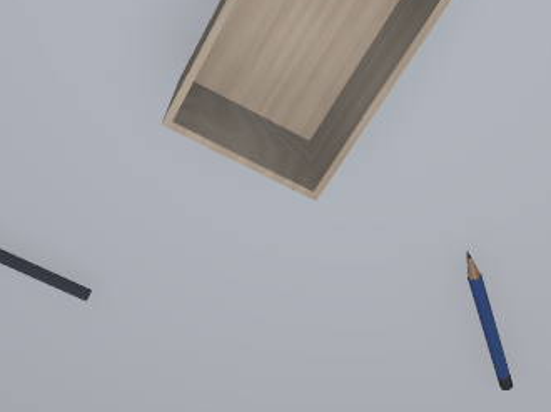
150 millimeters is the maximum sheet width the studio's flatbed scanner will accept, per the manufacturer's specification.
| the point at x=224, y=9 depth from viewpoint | 246 millimeters |
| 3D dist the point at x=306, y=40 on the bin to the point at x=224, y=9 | 64 millimeters |
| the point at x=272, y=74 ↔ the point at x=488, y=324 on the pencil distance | 180 millimeters |
